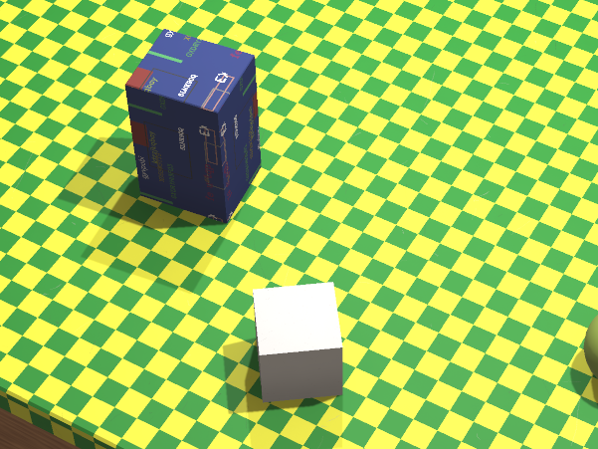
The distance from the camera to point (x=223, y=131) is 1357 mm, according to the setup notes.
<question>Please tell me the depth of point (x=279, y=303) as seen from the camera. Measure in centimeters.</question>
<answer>130.2 cm</answer>
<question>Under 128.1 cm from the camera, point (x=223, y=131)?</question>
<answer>no</answer>
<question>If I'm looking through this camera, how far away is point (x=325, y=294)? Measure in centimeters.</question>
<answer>130.6 cm</answer>
